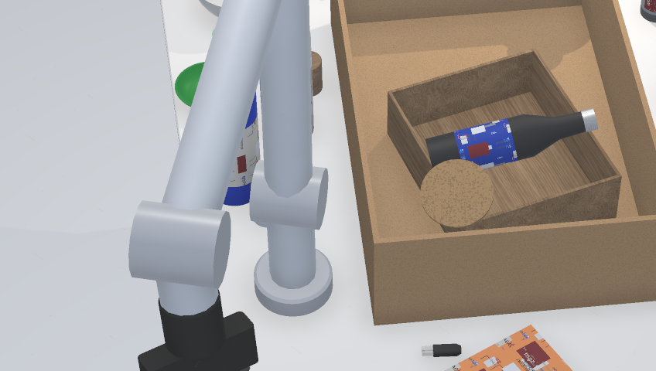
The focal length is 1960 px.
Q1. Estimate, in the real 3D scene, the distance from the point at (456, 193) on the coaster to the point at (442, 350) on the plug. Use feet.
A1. Looks like 0.7 feet.

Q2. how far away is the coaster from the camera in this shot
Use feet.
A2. Approximately 8.6 feet.

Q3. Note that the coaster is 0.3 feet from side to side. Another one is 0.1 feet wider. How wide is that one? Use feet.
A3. It works out to 0.4 feet.

